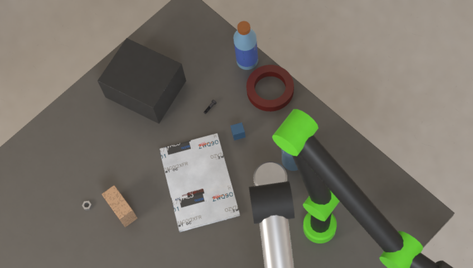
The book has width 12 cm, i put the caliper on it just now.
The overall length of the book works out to 18 cm.
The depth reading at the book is 155 cm.
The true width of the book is 12 cm.
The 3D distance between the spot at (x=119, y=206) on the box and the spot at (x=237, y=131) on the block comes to 28 cm.
